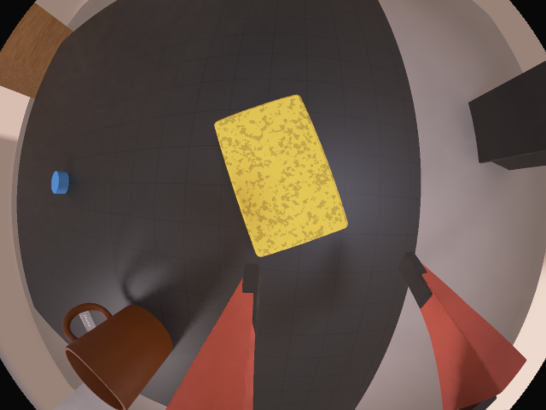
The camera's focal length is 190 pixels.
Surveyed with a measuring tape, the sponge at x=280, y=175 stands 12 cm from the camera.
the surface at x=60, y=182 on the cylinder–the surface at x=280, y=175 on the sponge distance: 29.8 cm
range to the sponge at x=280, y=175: 12 cm
